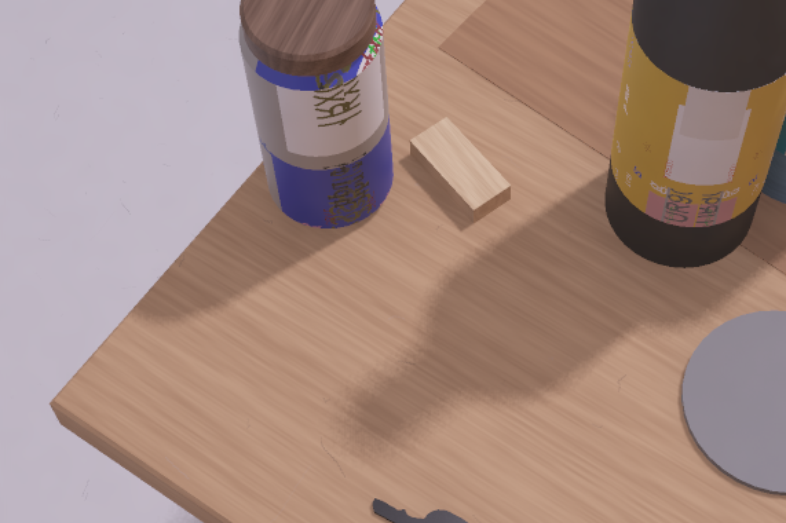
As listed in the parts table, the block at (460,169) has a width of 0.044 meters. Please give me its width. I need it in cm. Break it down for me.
Real size = 4.4 cm (given)
So the width is 4.4 cm.
